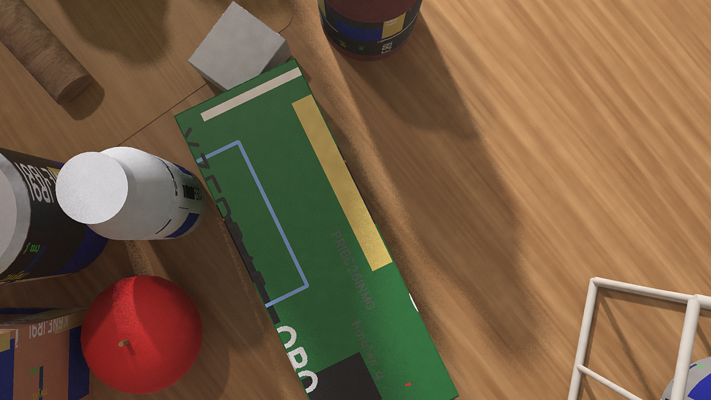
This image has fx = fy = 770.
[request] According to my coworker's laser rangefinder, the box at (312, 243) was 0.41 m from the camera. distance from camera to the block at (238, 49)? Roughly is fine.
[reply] approximately 0.45 m
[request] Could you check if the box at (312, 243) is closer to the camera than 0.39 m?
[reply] no
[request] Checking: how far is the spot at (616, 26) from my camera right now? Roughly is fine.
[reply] approximately 0.49 m
